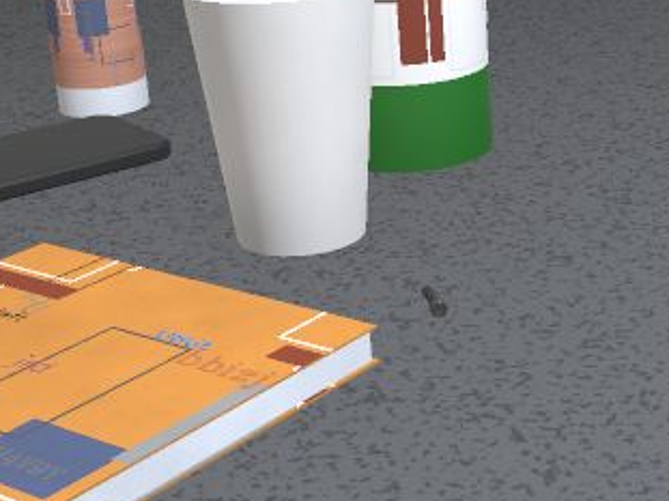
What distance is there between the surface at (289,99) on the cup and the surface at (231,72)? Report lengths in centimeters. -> approx. 2.4 centimetres
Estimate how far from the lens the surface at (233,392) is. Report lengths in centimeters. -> approx. 48.5 centimetres
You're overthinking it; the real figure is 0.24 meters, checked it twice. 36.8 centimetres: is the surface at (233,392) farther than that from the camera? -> no
